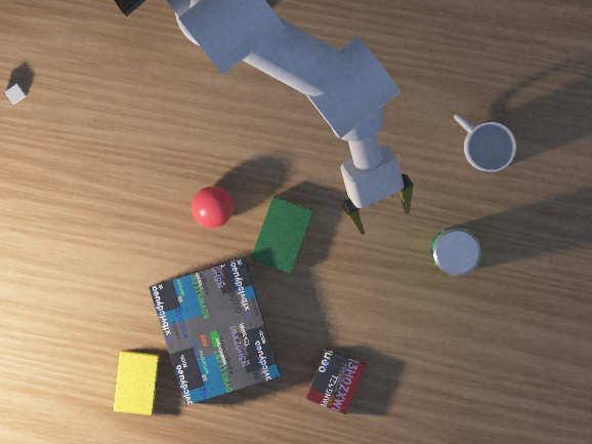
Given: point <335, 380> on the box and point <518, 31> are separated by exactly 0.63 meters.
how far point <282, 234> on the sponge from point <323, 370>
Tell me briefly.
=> Straight line: 0.23 meters.
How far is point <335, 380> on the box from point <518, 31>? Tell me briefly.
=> It's 0.63 meters, as stated.
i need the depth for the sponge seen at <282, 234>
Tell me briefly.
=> It's 4.8 meters away.
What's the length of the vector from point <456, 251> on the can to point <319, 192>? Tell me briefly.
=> Straight line: 0.26 meters.
